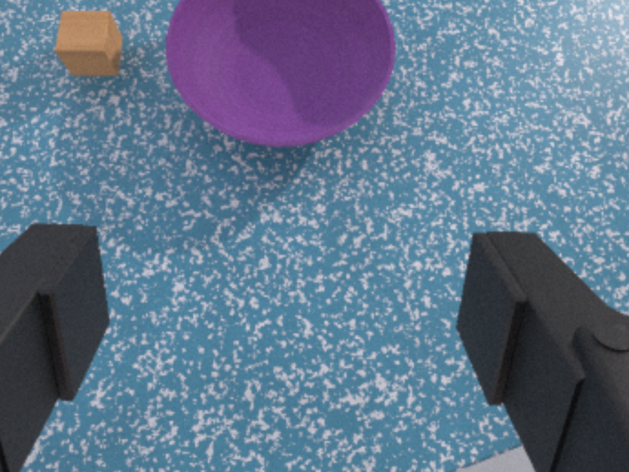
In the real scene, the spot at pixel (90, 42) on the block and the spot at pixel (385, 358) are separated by 0.279 meters, point to point.
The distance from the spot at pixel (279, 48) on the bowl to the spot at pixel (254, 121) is 0.064 meters.
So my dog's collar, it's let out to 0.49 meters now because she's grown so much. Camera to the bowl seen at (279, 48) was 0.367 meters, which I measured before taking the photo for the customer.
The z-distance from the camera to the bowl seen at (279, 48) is 0.367 meters.
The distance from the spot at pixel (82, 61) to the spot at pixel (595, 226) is 0.352 meters.
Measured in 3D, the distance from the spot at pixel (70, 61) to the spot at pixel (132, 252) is 0.136 meters.
